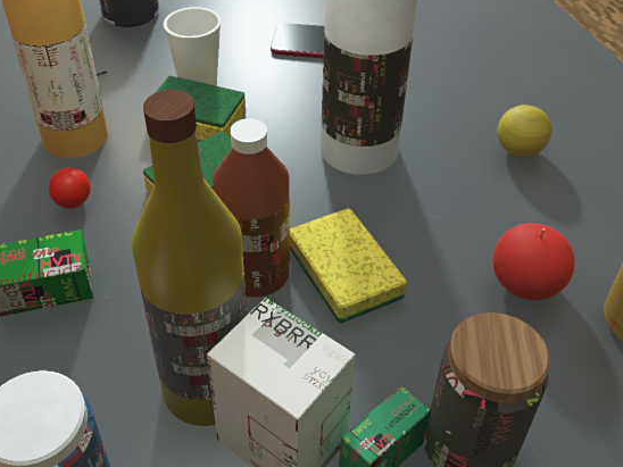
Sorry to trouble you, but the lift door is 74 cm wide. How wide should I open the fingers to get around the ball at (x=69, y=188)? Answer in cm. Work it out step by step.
Distance ≈ 80.5 cm
Edge pixels: (49, 188), (90, 188)
Span in pixels = 90 − 49 = 41 px
Focal length ≈ 780 px
Physical span = distance × span in pixels ÷ focal length = 80.5 × 41 ÷ 780 = 4.2 cm
